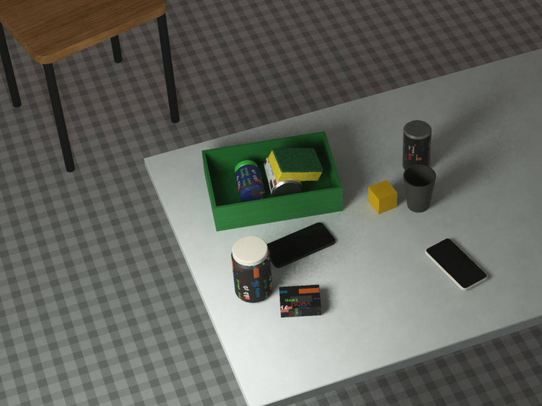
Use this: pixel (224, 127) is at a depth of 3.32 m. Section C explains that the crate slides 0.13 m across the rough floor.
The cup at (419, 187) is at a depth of 2.36 m.
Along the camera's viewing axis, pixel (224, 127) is 3.32 m out.
